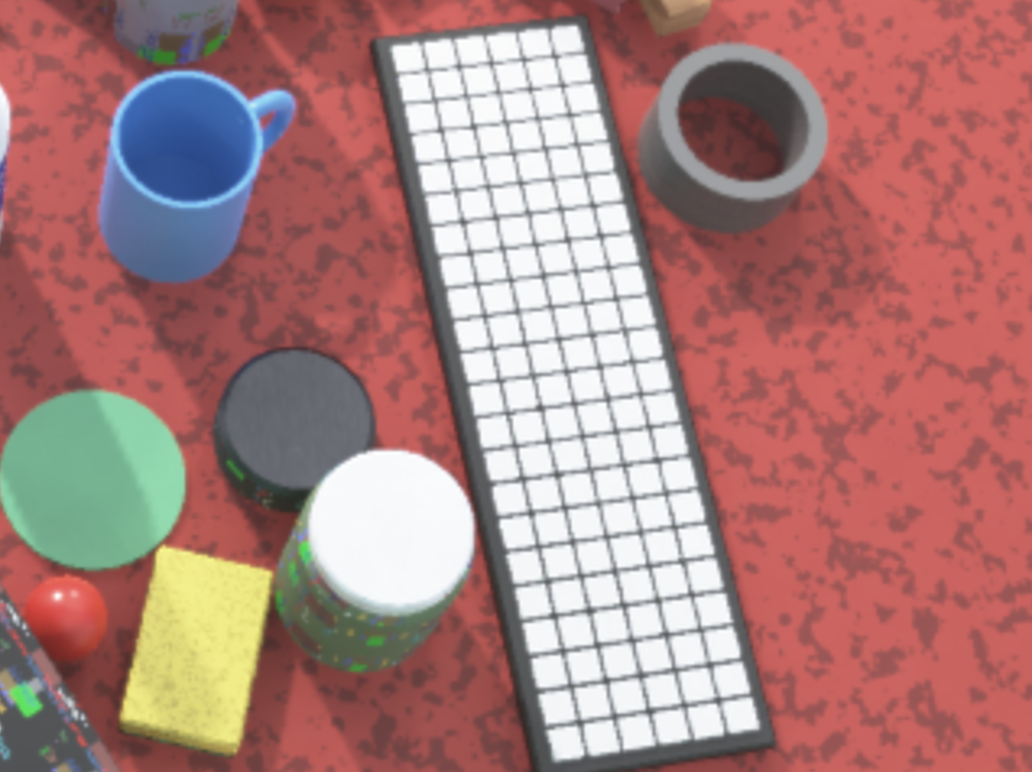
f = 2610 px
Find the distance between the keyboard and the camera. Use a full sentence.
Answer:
The keyboard has a depth from the camera of 1.42 meters.
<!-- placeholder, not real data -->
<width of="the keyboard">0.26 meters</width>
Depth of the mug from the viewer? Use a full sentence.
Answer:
The distance between the lens and the mug is 1.47 meters.
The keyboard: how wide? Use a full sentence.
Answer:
In reality, the keyboard is 0.13 meters wide.
